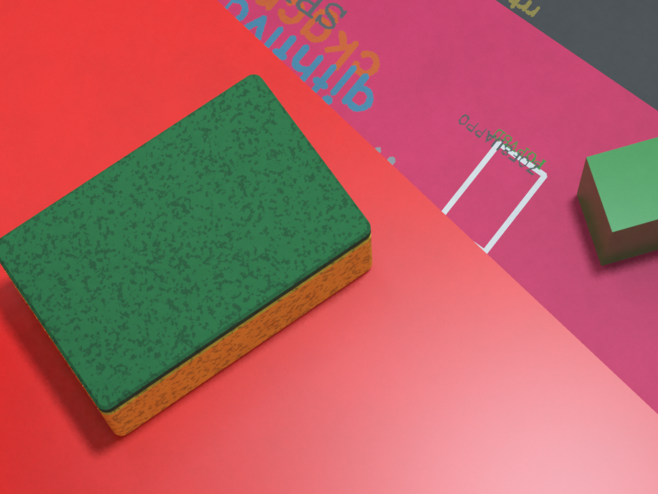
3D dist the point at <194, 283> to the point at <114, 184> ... 4.3 cm
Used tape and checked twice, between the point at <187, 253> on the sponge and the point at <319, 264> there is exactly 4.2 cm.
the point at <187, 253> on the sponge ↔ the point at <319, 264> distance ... 4.2 cm
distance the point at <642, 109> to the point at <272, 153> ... 13.5 cm
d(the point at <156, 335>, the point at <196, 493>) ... 6 cm
